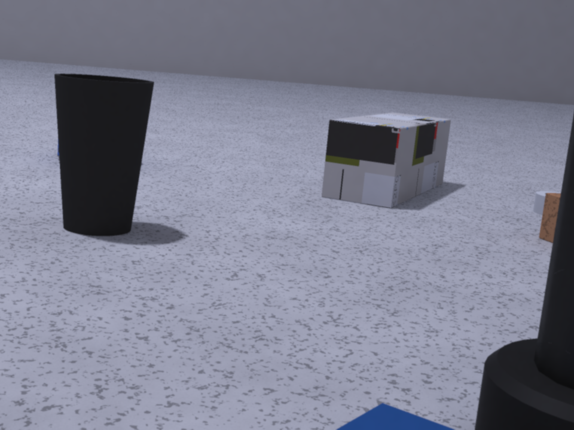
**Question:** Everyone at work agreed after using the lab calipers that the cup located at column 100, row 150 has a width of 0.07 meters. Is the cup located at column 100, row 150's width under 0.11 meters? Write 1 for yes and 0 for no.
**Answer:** 1

